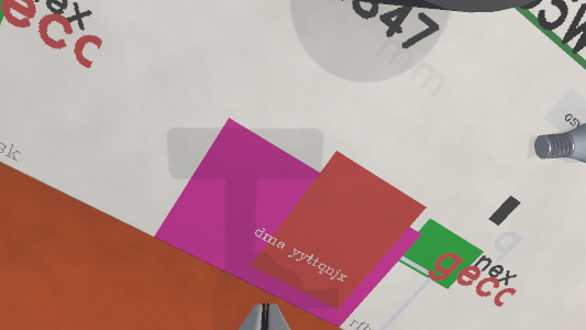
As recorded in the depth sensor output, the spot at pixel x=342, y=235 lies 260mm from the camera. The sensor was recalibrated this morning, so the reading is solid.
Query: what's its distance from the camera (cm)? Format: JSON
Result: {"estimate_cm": 26}
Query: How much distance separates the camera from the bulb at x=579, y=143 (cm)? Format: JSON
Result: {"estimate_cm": 22.2}
